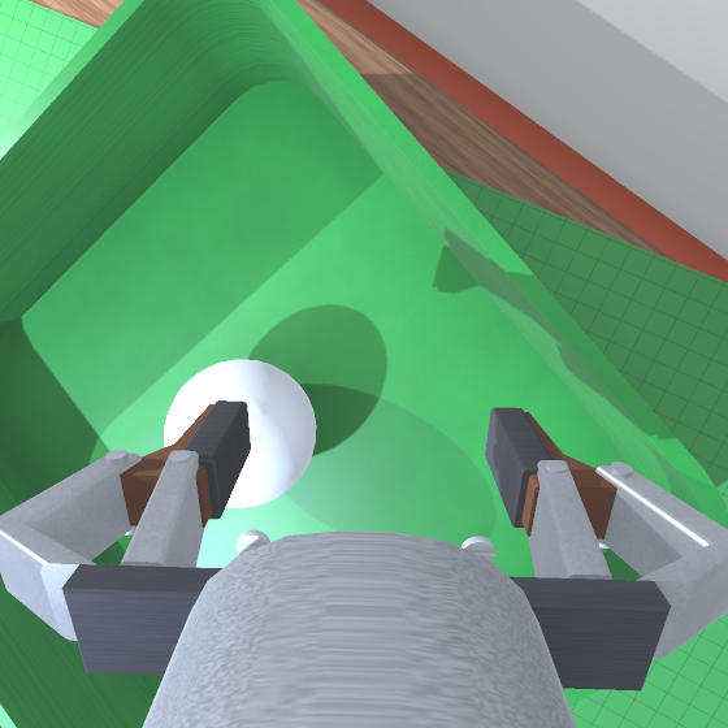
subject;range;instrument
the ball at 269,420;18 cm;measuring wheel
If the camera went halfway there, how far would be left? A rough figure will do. 9 cm
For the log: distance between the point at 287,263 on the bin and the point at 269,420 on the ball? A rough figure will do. 9 cm
